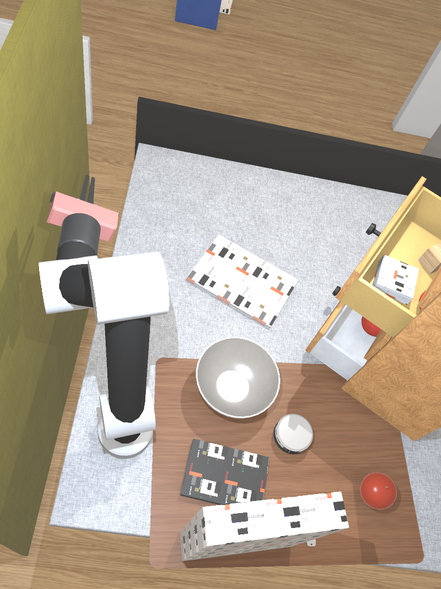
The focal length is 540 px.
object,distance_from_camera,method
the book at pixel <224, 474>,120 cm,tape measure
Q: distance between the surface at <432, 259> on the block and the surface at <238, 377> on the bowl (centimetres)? 52.9 cm
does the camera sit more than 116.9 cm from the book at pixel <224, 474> yes
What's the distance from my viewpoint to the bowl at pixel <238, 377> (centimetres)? 133 cm
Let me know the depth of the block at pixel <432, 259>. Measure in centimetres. 122.1 cm
